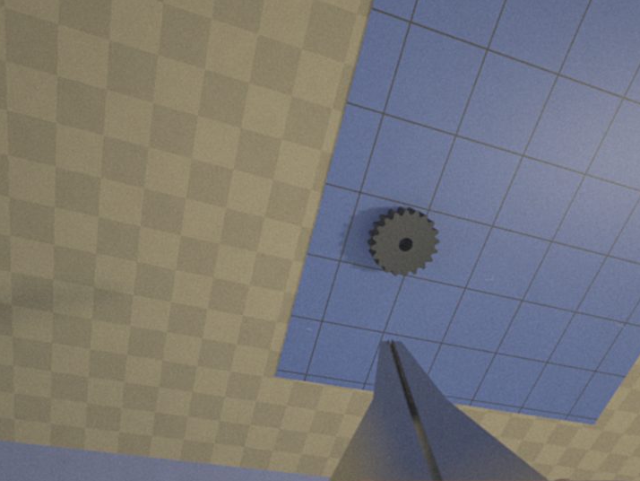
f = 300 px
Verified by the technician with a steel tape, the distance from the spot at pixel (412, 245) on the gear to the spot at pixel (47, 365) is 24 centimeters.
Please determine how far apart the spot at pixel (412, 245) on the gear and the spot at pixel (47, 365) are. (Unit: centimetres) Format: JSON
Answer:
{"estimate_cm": 24}
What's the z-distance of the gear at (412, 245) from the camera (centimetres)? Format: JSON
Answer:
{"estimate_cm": 17.2}
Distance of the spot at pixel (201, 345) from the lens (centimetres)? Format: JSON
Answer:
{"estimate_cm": 19.5}
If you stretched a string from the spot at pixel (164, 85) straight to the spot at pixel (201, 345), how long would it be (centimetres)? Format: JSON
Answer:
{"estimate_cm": 15.2}
